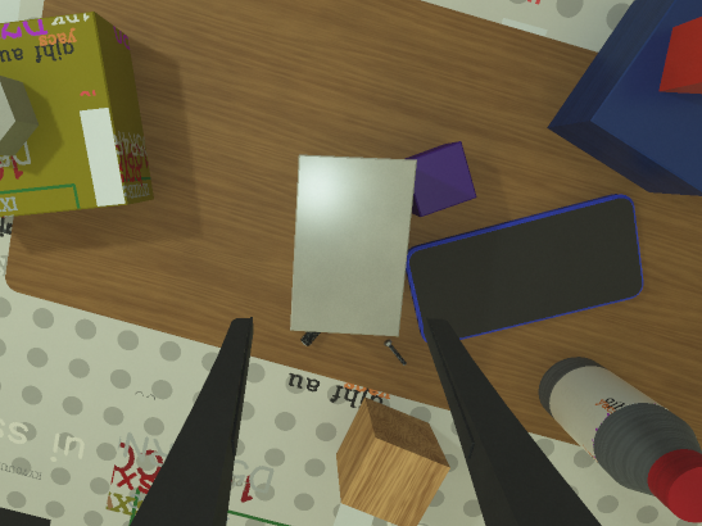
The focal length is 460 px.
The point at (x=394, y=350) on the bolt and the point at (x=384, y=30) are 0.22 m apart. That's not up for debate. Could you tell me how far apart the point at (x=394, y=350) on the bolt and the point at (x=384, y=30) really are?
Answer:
0.22 m
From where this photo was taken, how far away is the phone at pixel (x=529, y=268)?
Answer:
0.34 m
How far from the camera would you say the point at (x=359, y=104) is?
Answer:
0.31 m
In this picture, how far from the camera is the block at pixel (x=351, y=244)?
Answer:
0.25 m
